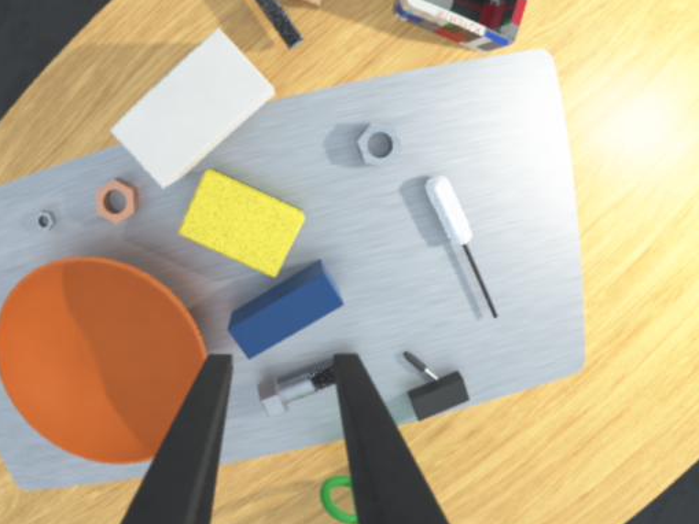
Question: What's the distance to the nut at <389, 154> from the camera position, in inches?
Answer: approximately 16.5 inches

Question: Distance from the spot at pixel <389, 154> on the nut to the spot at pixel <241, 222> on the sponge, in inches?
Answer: approximately 5.1 inches

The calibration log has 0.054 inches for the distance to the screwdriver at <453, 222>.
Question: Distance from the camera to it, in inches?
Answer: 0.054 inches can't be right. It looks like about 17.2 inches.

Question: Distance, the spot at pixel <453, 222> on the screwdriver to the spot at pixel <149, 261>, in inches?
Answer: approximately 10.2 inches

